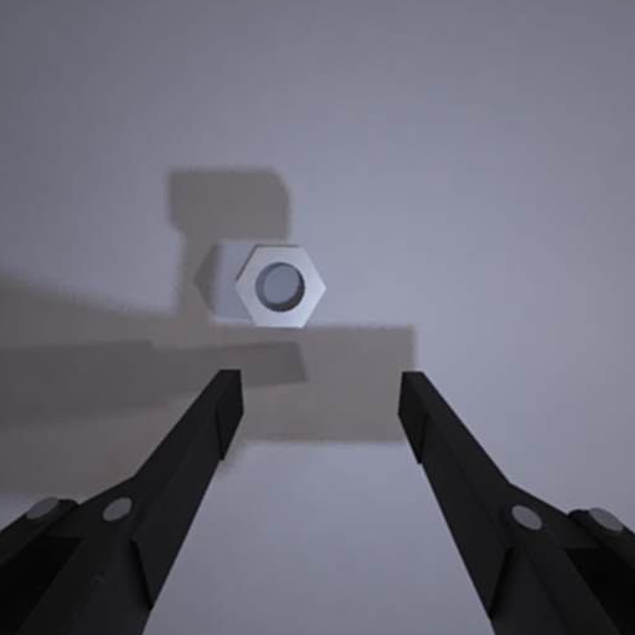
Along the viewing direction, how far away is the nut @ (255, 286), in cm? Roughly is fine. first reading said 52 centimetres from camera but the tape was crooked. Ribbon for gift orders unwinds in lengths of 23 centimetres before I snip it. The nut @ (255, 286) sits about 13 centimetres away.
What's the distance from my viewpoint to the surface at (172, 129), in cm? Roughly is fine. 15 centimetres from the camera.
